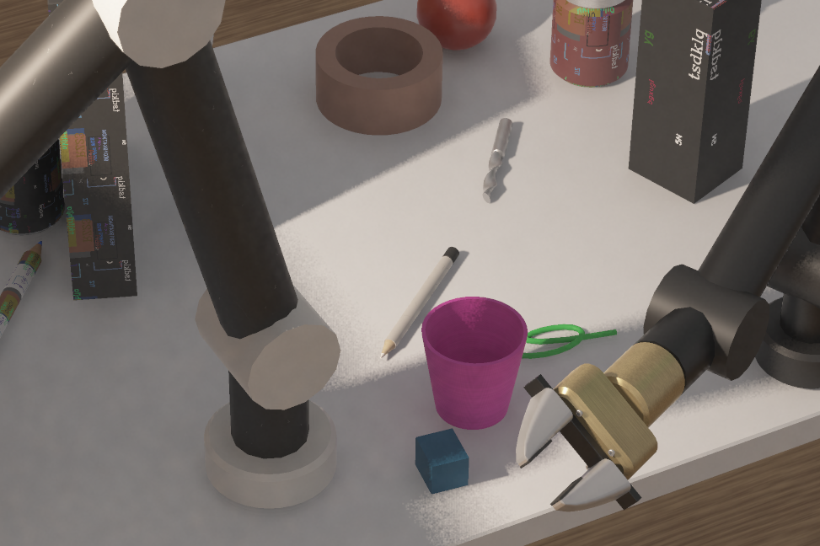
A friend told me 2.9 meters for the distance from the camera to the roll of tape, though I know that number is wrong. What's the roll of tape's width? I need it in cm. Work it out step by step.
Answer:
Depth ≈ 242.0 cm
Endpoints: (316, 75), (442, 75)
Size in the image = 442 − 316 = 126 px
Focal length ≈ 2820 px
Physical size = depth × size in the image / focal length = 242.0 × 126 / 2820 = 10.8 cm
